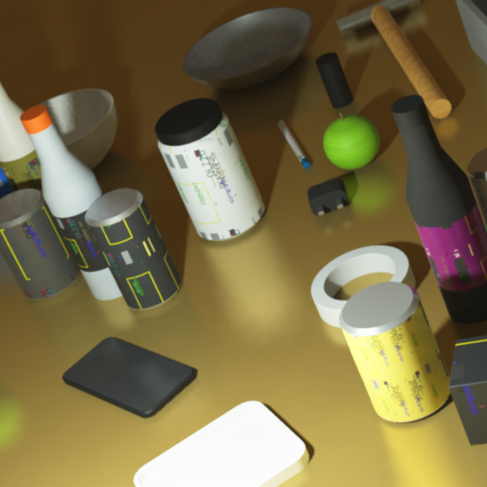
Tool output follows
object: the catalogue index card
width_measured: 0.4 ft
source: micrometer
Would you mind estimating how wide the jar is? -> approx. 0.3 ft
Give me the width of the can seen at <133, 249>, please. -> approx. 0.2 ft
